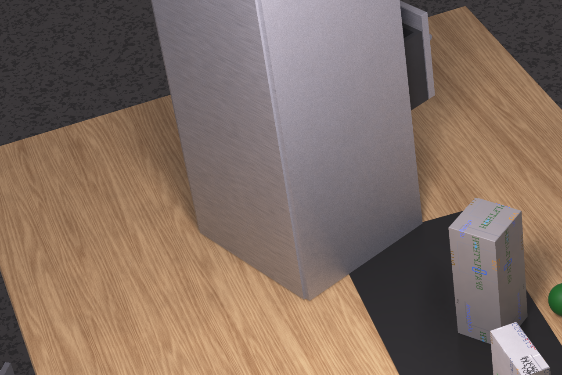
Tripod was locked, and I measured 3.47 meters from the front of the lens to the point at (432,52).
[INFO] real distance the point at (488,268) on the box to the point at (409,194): 0.36 meters
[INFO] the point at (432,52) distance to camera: 3.47 meters
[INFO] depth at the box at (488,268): 2.63 meters
